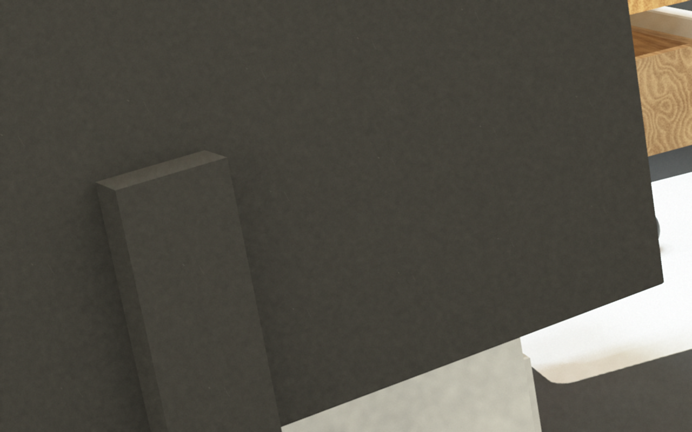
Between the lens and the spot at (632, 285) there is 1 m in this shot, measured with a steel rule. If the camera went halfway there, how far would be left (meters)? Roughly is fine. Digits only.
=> 0.5
